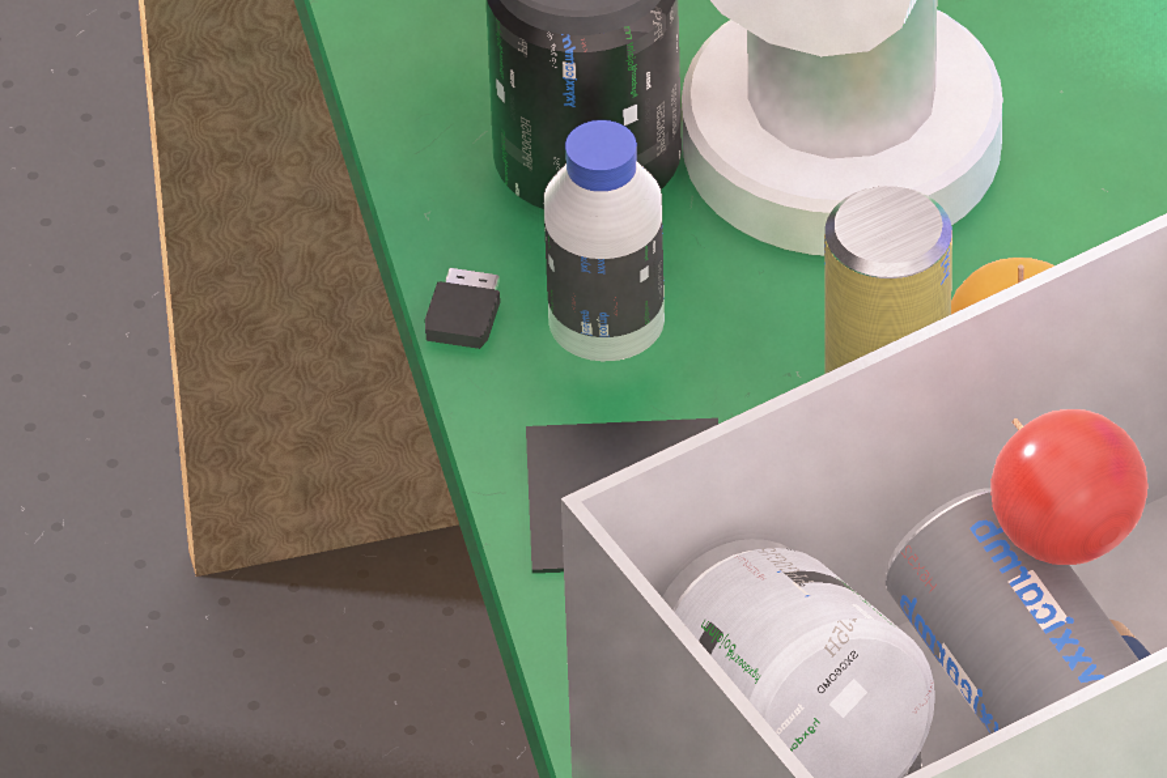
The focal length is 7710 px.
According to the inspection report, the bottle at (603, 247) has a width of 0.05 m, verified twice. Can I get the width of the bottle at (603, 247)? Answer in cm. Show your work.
Physical span ≈ 5.0 cm (given)
So the width is 5.0 cm.
